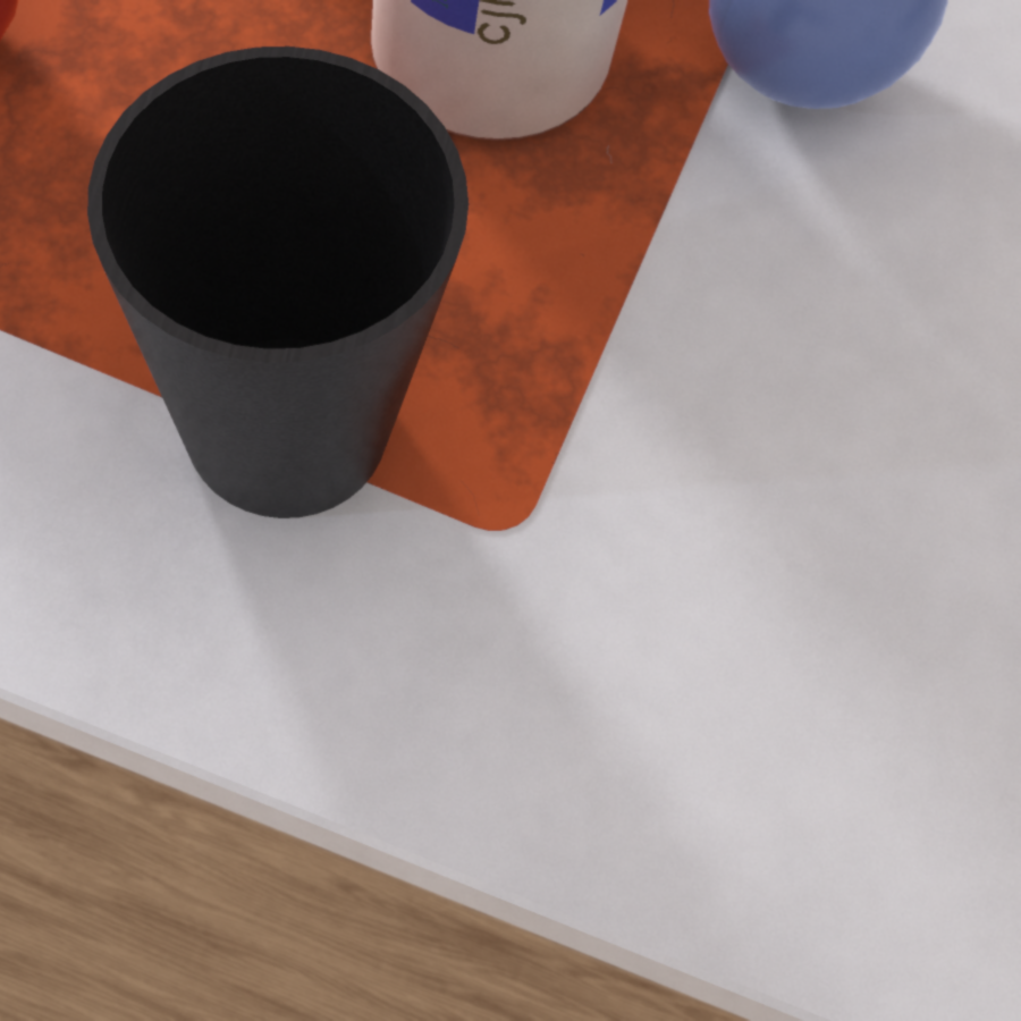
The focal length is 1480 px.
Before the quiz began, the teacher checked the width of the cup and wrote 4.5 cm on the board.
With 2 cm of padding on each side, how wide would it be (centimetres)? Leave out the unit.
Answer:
8.5
